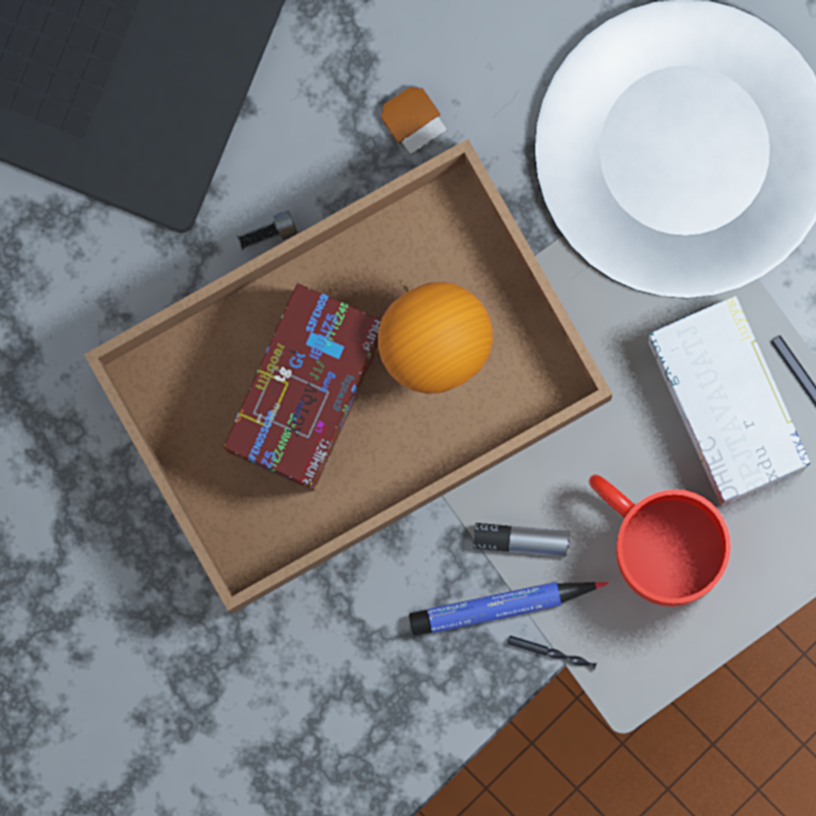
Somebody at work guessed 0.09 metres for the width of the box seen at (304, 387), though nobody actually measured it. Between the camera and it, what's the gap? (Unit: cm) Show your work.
Real span ~ 6.8 cm
Edges: (259, 366), (351, 407)
Span in the image = sqrt((351 - 259)**2 + (407 - 366)**2) = 101 px
Focal length ~ 6170 px
Depth = focal length * real span / span in the image = 6170 * 6.8 / 101 = 415.4 cm
